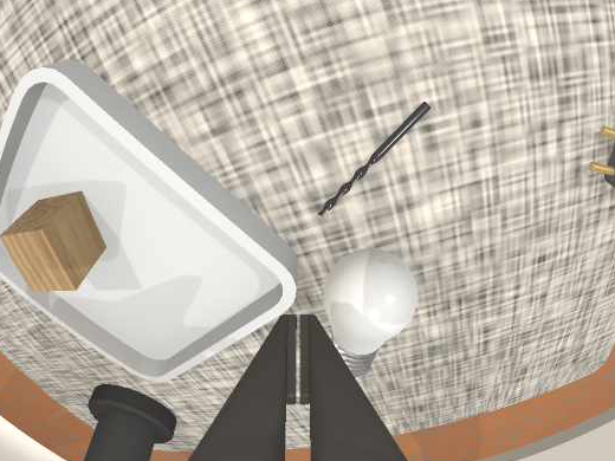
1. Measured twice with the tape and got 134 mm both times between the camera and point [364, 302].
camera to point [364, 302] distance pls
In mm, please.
134 mm
